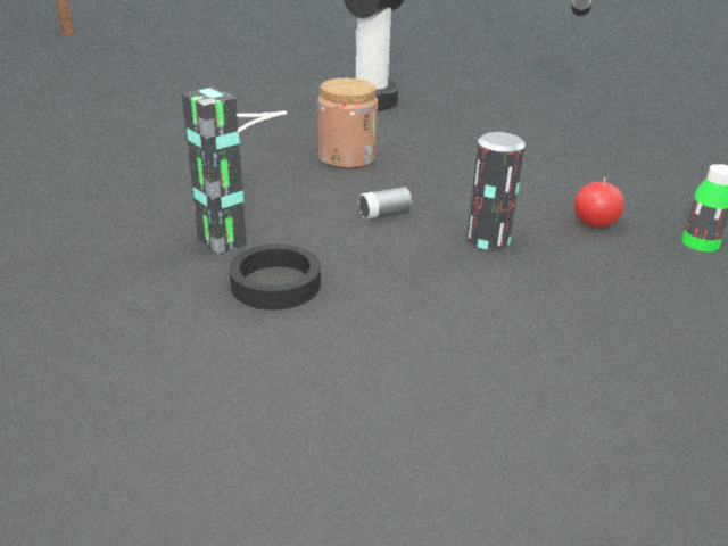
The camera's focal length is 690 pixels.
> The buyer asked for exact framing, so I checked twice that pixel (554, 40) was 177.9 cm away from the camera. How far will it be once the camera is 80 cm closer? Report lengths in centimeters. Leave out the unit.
97.9
